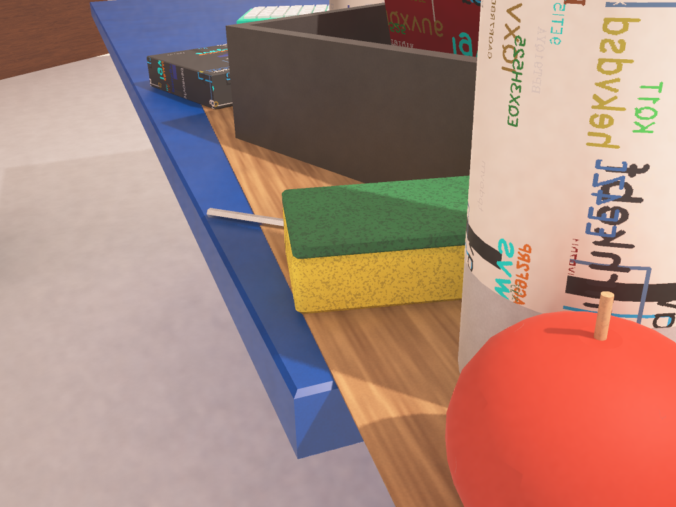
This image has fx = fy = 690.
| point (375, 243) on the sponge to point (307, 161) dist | 18.2 cm |
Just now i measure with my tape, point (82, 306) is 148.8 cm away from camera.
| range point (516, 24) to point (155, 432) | 107.1 cm |
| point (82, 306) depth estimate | 148.8 cm |
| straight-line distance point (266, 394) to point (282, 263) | 94.3 cm |
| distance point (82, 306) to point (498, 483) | 147.9 cm |
